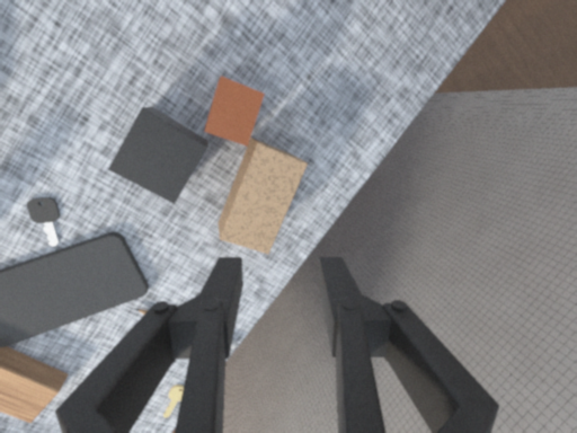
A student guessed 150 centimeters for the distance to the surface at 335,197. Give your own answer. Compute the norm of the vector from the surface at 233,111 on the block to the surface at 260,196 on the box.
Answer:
7.7 centimeters
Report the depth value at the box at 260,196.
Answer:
29.8 centimeters
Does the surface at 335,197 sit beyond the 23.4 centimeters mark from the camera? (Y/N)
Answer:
Y
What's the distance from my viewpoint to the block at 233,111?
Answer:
26.3 centimeters
